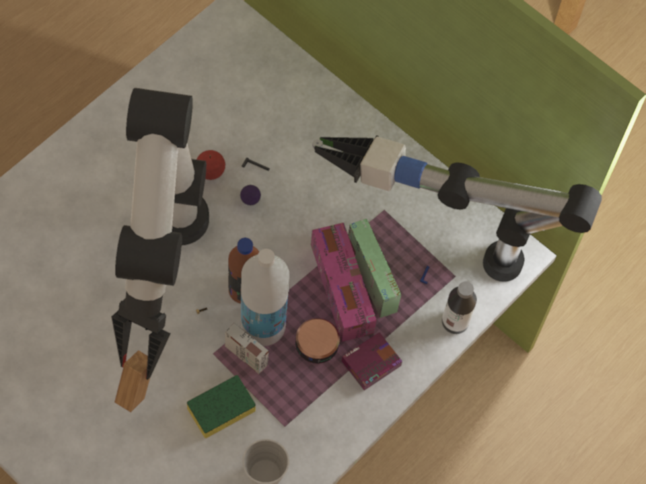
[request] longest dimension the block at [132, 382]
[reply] approximately 0.11 m
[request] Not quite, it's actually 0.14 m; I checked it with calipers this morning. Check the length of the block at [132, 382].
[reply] 0.14 m
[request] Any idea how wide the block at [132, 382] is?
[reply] approximately 0.07 m
